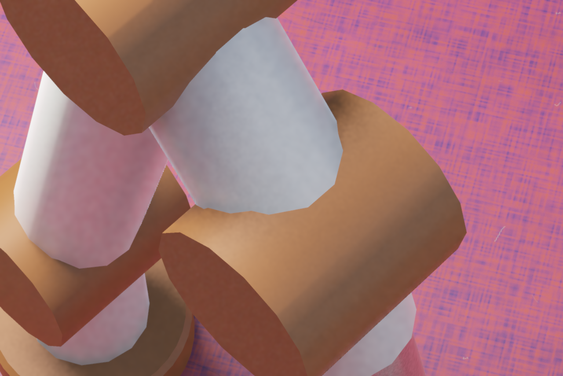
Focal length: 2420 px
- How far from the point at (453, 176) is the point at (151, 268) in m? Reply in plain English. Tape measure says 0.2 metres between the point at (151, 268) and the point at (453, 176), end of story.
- The stated value is 0.2 metres.
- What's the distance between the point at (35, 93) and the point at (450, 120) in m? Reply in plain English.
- Straight line: 0.3 metres.
